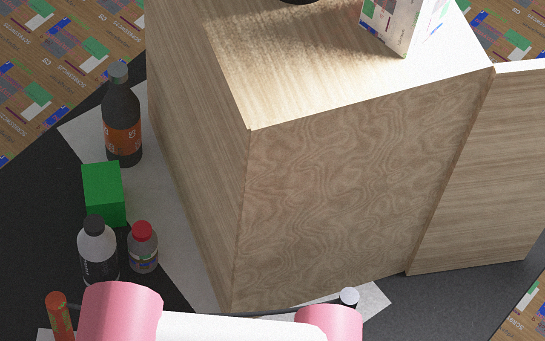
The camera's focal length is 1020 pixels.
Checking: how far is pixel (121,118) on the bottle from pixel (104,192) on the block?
11.5 centimeters

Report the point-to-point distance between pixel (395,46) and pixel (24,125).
184 centimeters

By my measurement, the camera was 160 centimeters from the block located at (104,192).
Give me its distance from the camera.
160 centimeters

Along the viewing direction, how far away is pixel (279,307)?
159.5 centimeters

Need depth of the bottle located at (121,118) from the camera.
159.7 centimeters

